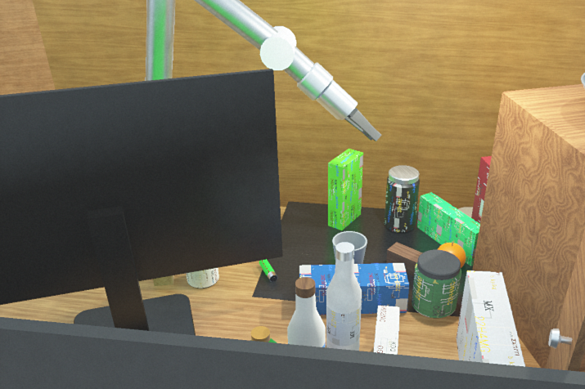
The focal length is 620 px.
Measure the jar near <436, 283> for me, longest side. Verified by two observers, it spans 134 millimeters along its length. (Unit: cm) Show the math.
Physical size = 13.4 cm (given)
Answer: 13.4 cm
